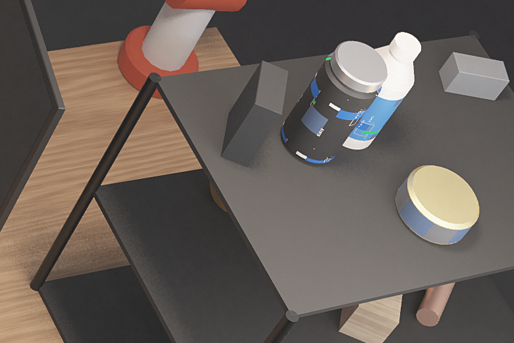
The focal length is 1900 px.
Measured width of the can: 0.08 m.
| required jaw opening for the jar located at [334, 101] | 0.06 m |
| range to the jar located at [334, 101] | 1.86 m |
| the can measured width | 0.08 m |
